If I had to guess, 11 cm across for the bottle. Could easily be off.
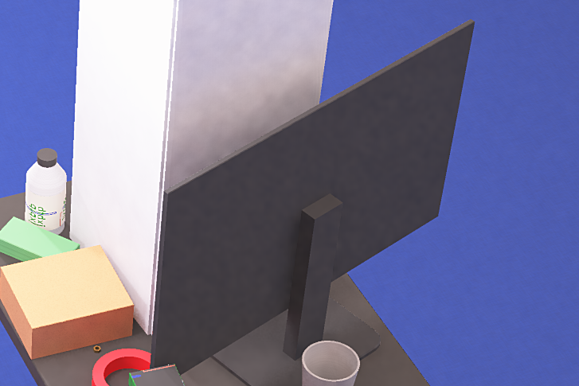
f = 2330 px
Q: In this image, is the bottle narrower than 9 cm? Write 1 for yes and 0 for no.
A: 1
